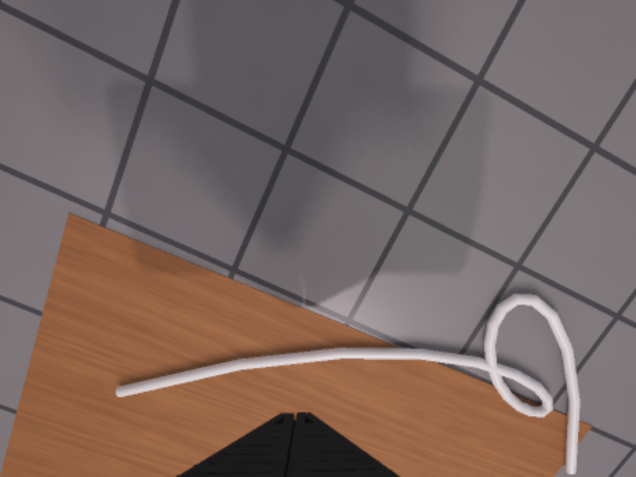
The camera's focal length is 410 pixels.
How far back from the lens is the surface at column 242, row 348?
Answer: 18 cm
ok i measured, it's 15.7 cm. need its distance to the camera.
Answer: 15.7 cm
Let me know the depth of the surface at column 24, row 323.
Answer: 15.8 cm
